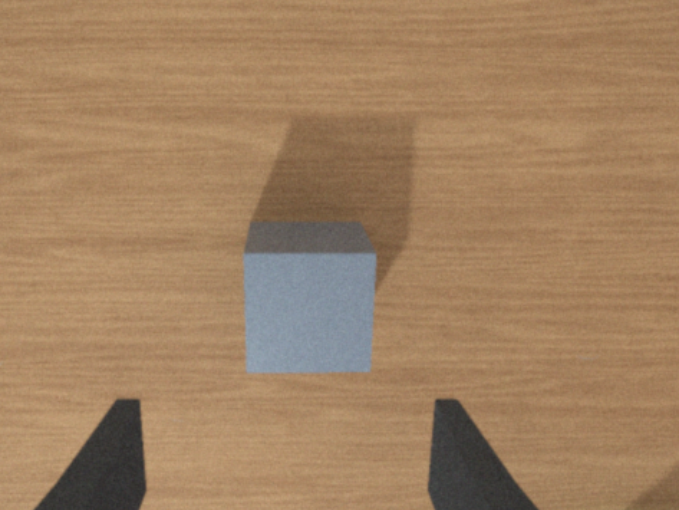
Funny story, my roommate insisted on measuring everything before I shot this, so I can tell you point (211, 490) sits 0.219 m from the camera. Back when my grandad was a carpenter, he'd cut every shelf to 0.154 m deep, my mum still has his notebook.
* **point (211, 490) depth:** 0.219 m
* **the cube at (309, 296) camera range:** 0.163 m
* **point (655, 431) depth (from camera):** 0.227 m
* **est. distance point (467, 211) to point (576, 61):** 0.053 m
